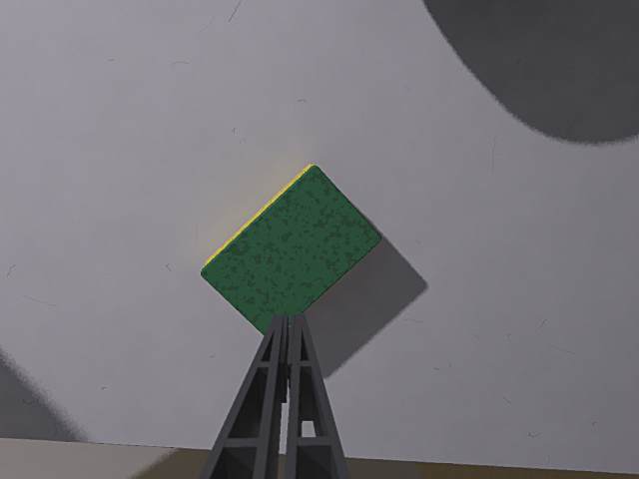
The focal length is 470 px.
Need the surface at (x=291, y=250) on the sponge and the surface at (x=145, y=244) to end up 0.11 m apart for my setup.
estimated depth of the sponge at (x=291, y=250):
0.281 m
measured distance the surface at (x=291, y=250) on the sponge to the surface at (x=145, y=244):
0.096 m
